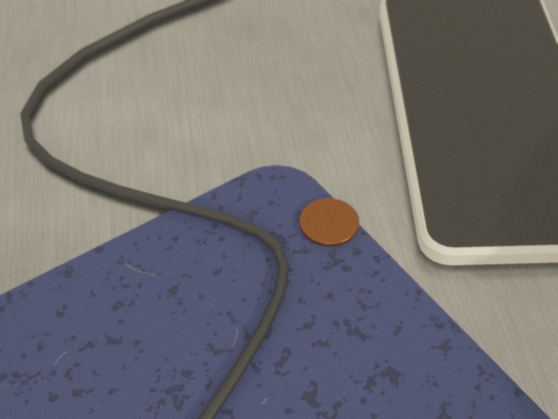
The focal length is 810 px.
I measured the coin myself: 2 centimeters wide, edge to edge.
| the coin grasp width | 2 centimeters |
